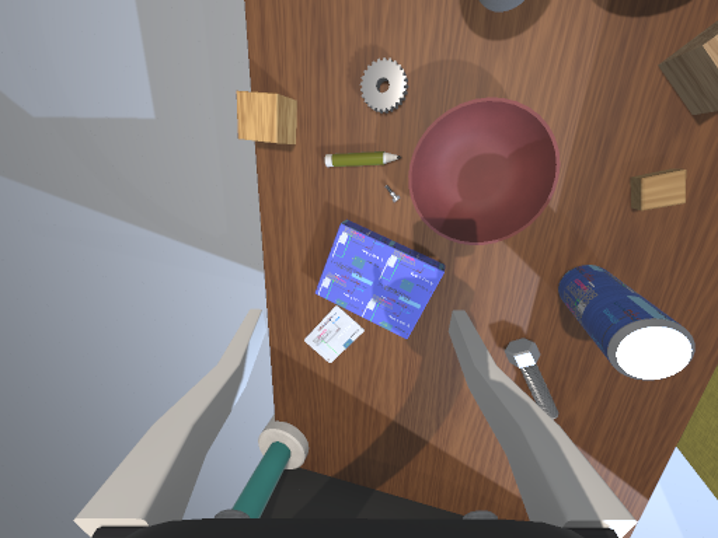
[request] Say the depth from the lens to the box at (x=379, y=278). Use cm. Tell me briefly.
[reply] Roughly 39 cm.
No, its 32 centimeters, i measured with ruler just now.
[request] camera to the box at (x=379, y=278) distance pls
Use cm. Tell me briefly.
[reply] 32 cm from the camera.
